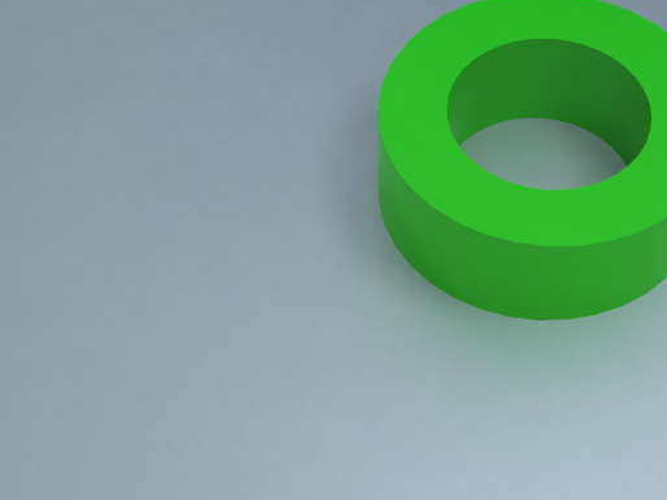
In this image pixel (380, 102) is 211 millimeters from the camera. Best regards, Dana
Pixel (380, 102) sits 211 millimeters from the camera.
